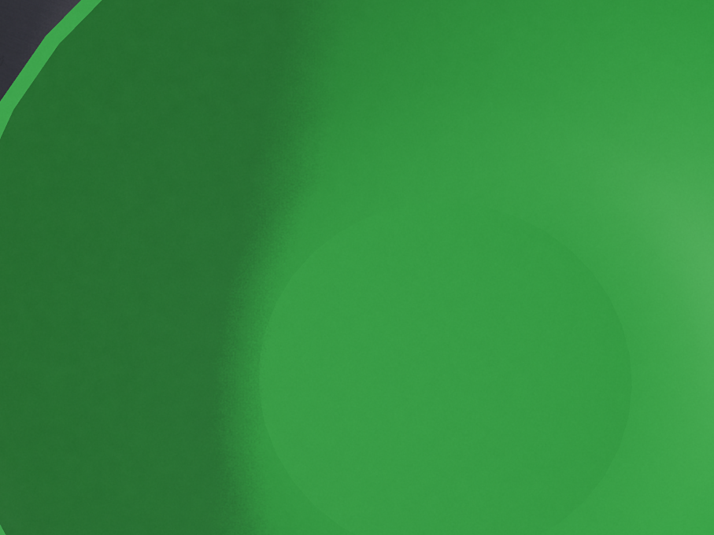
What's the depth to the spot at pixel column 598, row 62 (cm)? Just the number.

37.6

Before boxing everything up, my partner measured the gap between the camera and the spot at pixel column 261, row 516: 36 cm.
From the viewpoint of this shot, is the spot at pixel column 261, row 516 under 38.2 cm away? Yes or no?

yes

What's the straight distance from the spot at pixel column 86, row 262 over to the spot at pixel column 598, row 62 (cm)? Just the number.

11

